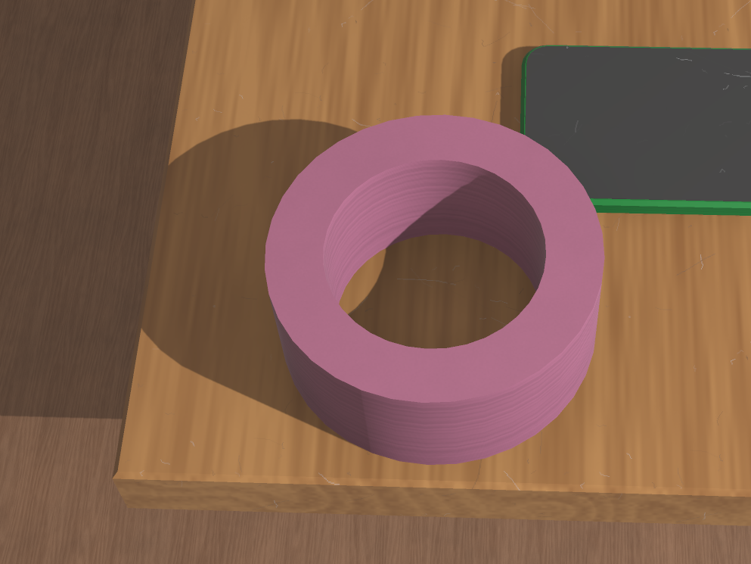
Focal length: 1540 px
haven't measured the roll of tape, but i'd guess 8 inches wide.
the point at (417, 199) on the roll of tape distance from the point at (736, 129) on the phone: 5 inches
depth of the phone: 23 inches
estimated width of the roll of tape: 4 inches
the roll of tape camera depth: 22 inches
